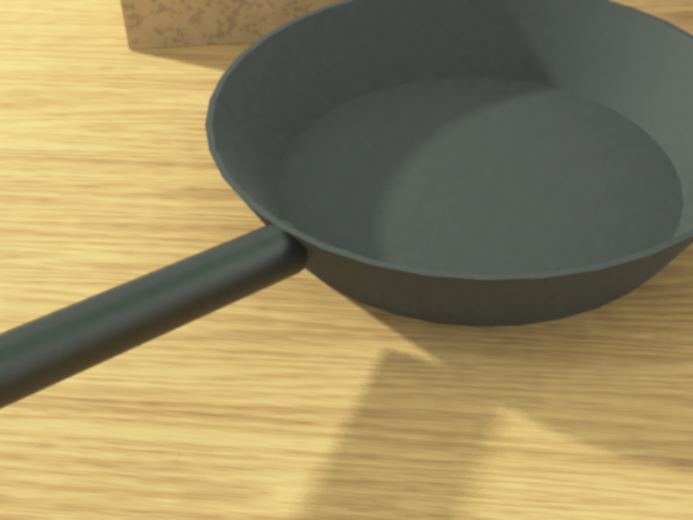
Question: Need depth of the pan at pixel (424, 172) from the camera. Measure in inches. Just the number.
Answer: 19.9

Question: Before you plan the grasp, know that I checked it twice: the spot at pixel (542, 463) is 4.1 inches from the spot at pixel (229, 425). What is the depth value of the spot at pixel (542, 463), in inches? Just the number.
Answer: 13.6

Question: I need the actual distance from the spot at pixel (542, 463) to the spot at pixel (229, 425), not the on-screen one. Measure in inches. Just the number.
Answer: 4.1

